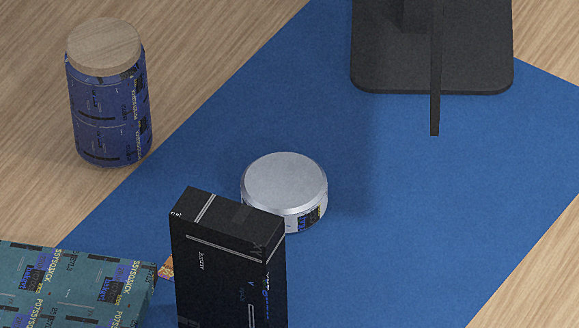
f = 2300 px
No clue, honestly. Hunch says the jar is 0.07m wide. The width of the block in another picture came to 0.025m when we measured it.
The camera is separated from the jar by 2.23m.
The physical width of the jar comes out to 0.08m.
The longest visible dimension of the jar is 0.16m.
